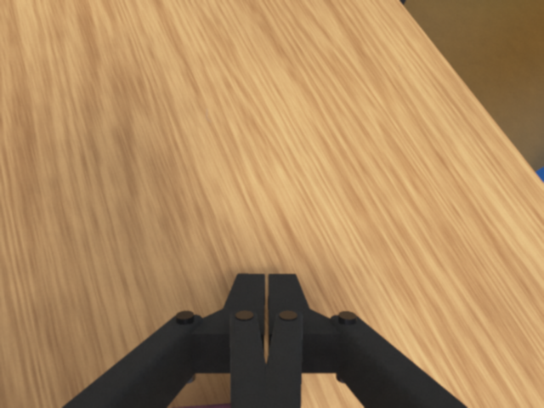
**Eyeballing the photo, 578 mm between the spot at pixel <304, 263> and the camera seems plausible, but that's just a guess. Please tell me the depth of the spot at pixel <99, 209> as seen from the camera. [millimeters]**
Depth: 140 millimetres.

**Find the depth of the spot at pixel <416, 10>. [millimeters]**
The depth is 1669 millimetres.

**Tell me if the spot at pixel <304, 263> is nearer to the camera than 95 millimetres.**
no

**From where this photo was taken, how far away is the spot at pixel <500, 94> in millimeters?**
Around 1521 millimetres.

